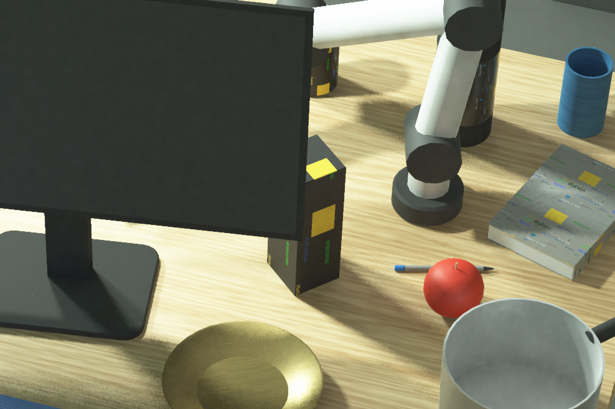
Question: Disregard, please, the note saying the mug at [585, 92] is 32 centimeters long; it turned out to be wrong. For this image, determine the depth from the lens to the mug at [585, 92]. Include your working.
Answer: Physical size ≈ 12.9 cm
Opposite edges: (578, 137), (591, 47)
Size in pixels = √((591 - 578)² + (137 - 47)²) = 91 px
Focal length ≈ 2500 px
Depth = focal length × physical size / size in pixels = 2500 × 12.9 / 91 = 354.4 cm
